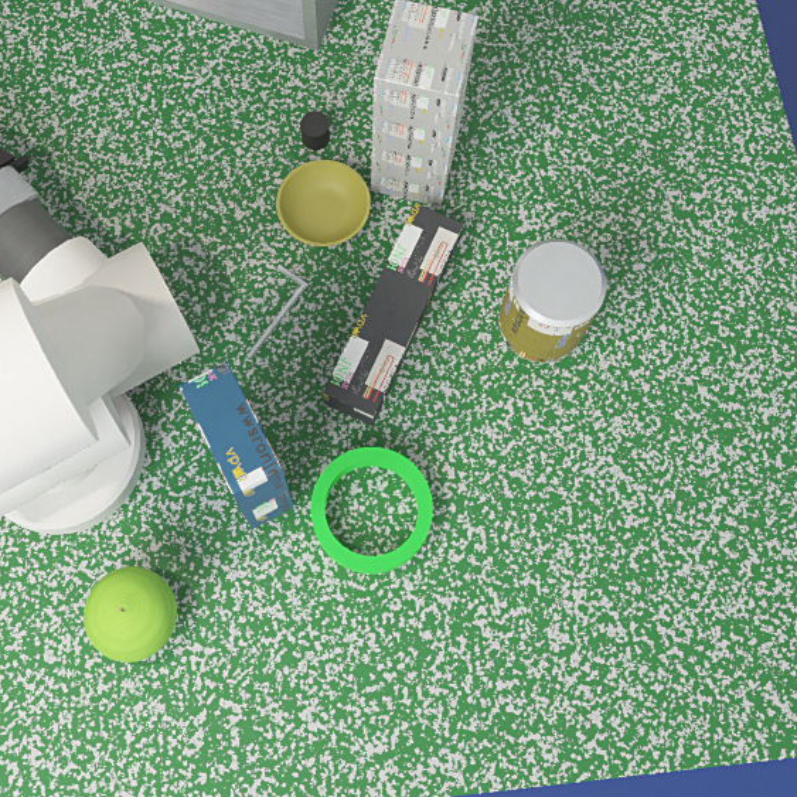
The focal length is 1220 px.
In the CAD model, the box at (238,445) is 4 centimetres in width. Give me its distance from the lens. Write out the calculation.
True span = 4.0 cm, as given
Edge pixels: (214, 457), (263, 433)
Span in the image = sqrt((263 - 214)^2 + (457 - 433)^2) = 55 px
Distance = focal length * true span / span in the image = 1220 * 4.0 / 55 = 88.7 cm
